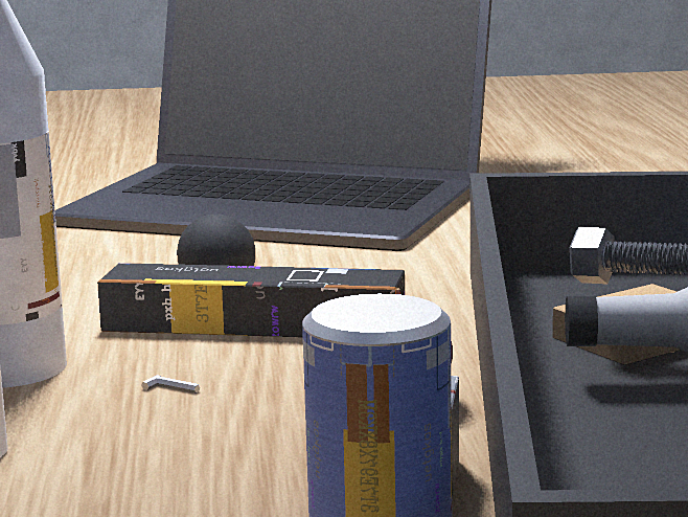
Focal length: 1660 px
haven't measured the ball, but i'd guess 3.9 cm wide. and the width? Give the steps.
Depth ≈ 118.0 cm
Opposite edges: (179, 240), (252, 240)
Size in pixels = 252 - 179 = 73 px
Actual size = depth × size in pixels / focal length = 118.0 × 73 / 1660 = 5.2 cm
